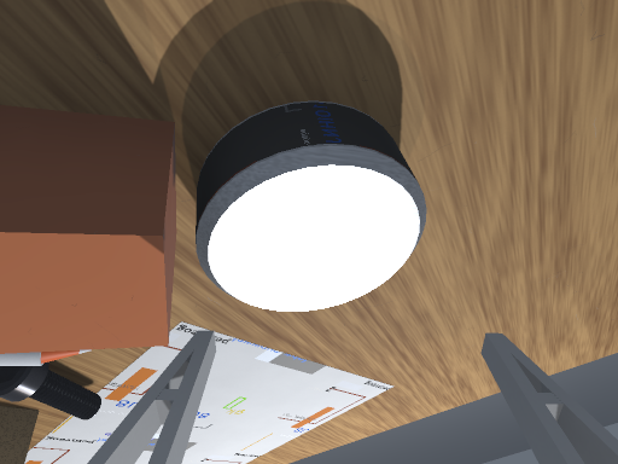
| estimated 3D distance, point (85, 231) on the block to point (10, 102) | 0.061 m |
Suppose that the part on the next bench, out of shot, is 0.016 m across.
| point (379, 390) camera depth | 0.35 m |
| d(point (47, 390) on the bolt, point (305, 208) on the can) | 0.191 m |
